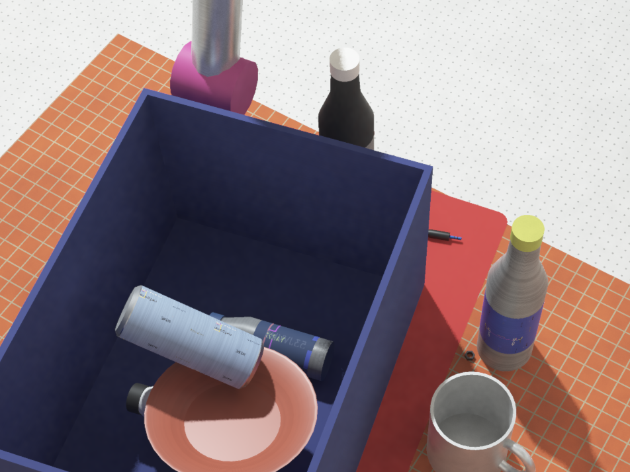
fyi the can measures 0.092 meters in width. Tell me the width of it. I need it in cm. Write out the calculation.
Physical size: about 9.2 cm (your figure)
Answer: 9.2 cm
